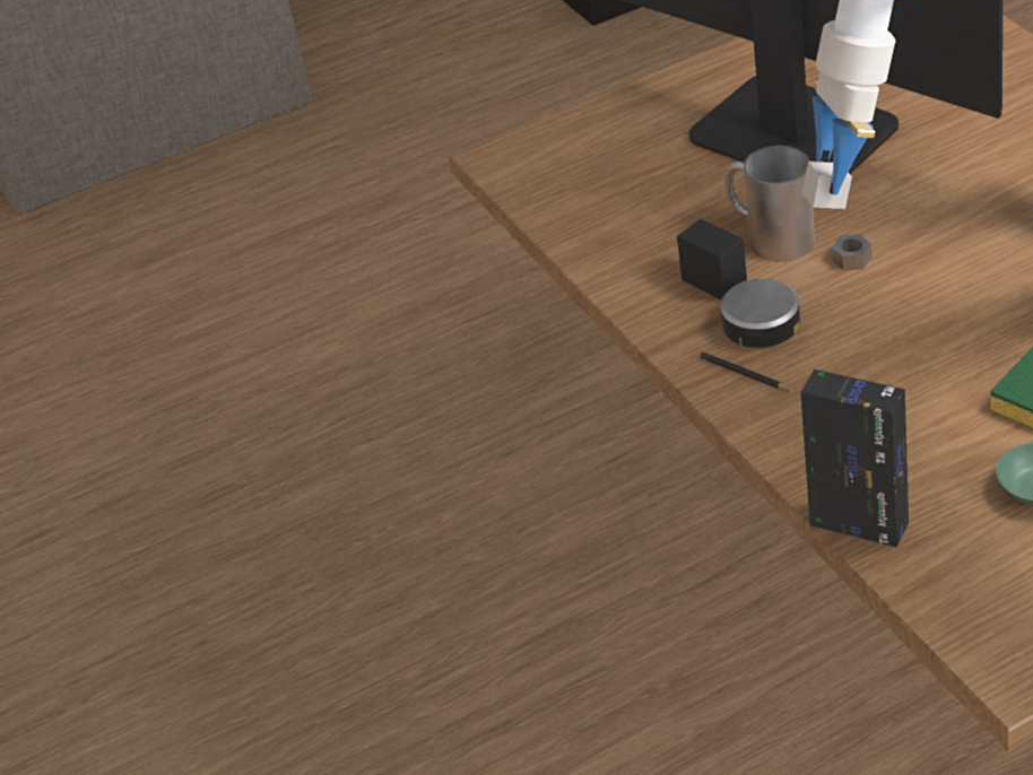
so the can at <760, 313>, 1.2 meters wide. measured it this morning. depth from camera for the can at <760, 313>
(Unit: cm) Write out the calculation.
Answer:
1.2 meters can't be right, so I'll go by the picture.
True size ≈ 8.5 cm
Opposite edges: (721, 317), (799, 309)
Size in pixels = √((799 - 721)² + (317 - 309)²) = 78 px
Focal length ≈ 2030 px
Distance = focal length · true size / size in pixels = 2030 · 8.5 / 78 = 221.2 cm
